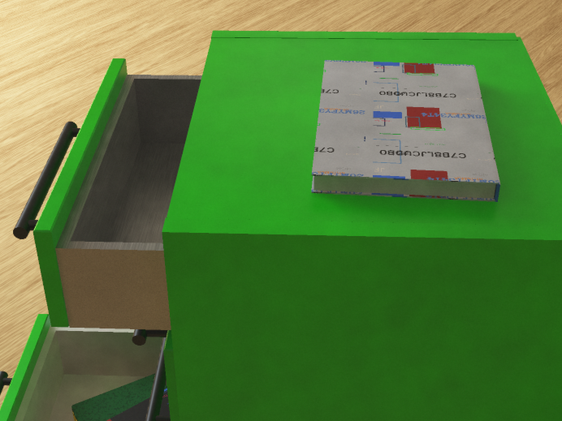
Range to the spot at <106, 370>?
About 985 millimetres.
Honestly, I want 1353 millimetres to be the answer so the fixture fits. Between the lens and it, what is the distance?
About 985 millimetres.
